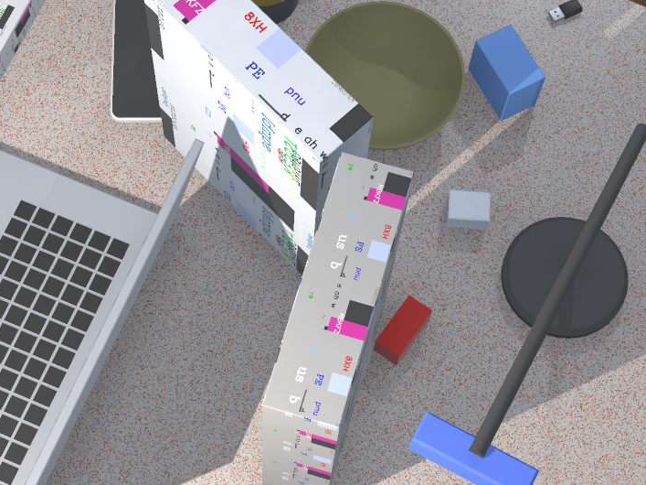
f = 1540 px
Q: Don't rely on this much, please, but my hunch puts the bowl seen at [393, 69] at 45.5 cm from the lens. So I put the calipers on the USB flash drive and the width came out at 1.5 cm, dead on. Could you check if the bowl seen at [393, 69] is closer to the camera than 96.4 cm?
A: no
